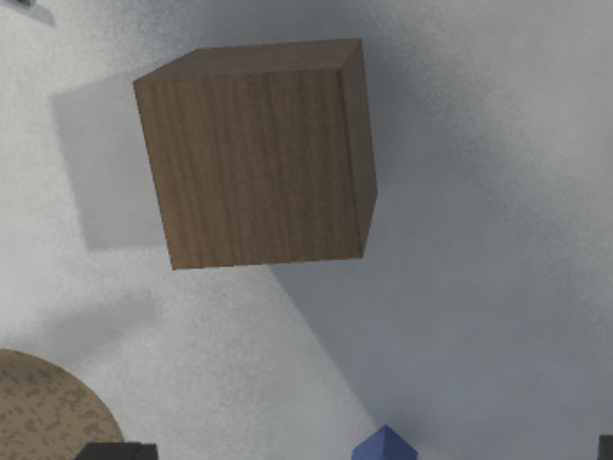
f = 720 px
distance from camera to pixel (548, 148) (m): 0.257
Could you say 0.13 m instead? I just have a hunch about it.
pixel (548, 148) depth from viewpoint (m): 0.257
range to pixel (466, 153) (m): 0.263
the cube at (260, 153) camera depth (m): 0.214
